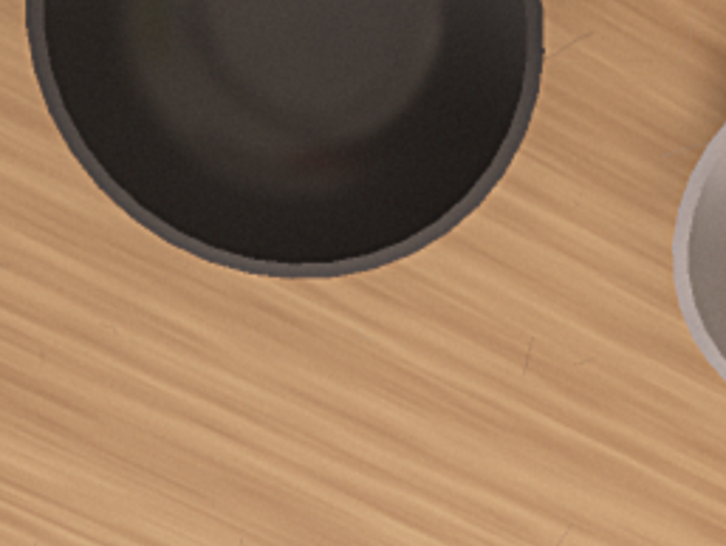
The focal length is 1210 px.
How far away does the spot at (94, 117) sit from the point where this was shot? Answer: About 0.23 m.
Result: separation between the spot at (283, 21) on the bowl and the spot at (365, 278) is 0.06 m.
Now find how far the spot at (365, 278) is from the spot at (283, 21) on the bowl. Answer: 0.06 m.
